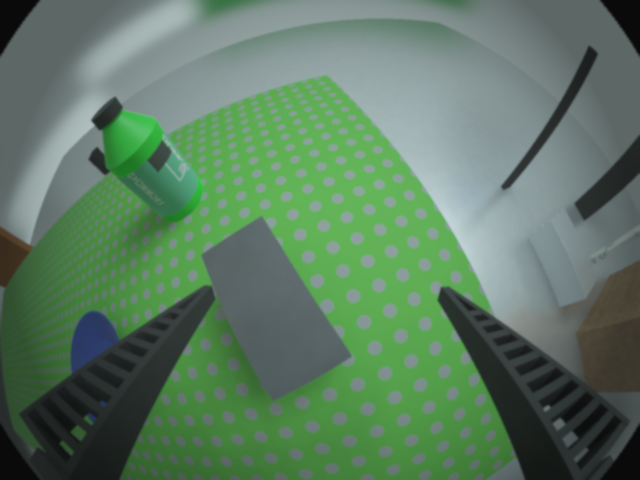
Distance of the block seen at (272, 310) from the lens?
Approx. 12.2 centimeters.

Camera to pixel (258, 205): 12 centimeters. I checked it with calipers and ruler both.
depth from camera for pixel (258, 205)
12 centimeters.

